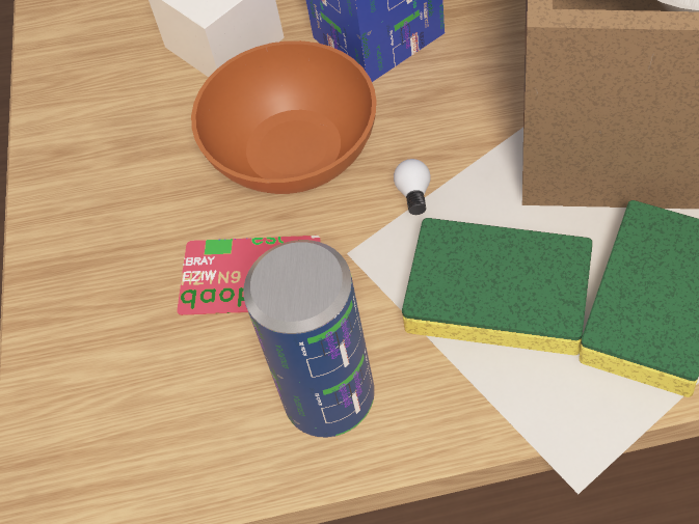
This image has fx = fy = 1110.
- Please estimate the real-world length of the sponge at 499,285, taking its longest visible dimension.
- 106 millimeters.
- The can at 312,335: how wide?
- 49 millimeters.
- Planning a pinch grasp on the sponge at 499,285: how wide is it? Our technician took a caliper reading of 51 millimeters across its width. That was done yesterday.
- 51 millimeters.
